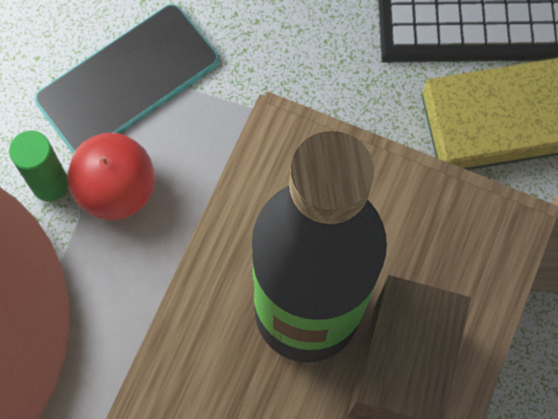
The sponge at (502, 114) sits 81cm from the camera.
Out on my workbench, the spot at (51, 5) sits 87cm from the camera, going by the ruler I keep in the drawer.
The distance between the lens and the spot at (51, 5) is 87cm.
